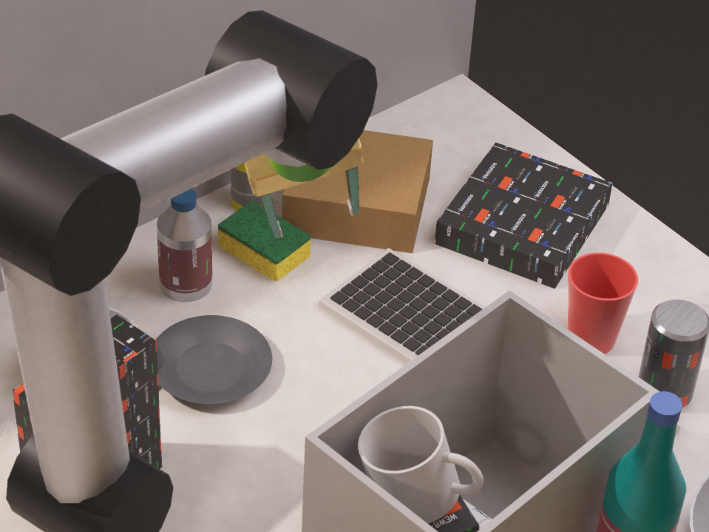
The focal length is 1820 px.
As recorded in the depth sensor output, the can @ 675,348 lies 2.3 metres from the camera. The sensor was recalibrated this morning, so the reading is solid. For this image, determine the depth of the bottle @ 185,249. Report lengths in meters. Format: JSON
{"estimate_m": 2.4}
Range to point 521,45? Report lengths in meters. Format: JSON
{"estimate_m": 4.2}
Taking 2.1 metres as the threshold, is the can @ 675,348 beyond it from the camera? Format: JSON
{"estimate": true}
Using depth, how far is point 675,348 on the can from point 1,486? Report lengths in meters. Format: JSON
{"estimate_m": 0.9}
